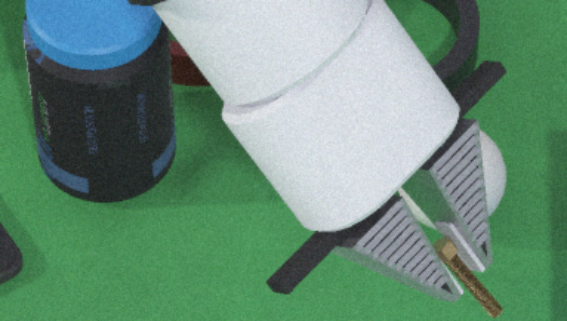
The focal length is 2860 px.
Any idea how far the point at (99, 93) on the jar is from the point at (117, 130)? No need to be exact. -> Straight line: 3 cm.
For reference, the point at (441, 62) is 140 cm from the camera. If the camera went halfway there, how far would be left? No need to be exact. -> That would be 70 cm.
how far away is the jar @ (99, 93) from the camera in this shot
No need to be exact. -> Depth: 130 cm.
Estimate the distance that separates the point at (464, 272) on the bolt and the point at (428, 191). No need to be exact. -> 4 cm
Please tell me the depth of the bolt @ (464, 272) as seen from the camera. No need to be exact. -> The depth is 109 cm.
